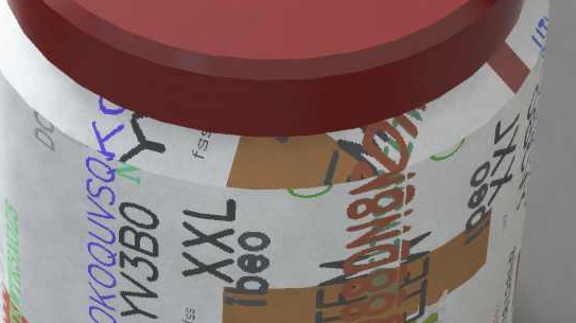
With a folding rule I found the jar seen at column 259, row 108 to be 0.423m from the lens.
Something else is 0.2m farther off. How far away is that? 0.623m
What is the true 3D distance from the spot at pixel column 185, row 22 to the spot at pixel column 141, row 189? 0.026m
